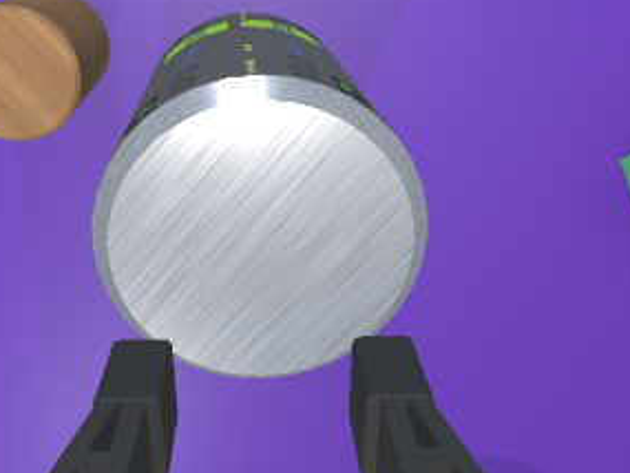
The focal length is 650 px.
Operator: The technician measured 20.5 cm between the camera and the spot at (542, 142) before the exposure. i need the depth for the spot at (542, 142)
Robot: 20.5 cm
